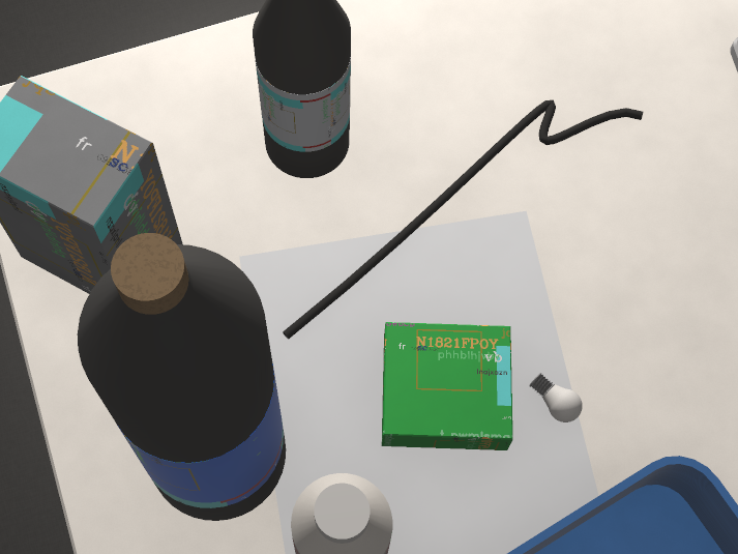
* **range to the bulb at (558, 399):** 31 inches.
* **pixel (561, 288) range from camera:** 33 inches.
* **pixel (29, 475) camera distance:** 67 inches.
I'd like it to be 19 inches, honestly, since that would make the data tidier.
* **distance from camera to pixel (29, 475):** 67 inches.
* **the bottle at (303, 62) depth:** 29 inches.
